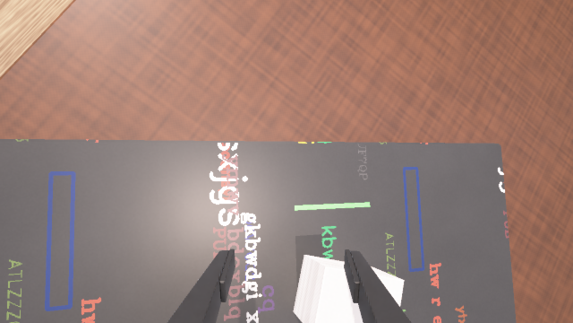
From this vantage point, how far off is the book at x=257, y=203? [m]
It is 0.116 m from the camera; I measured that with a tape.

0.116 m

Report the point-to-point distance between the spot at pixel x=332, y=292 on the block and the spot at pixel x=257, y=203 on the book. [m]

roughly 0.038 m

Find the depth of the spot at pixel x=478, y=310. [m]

roughly 0.136 m

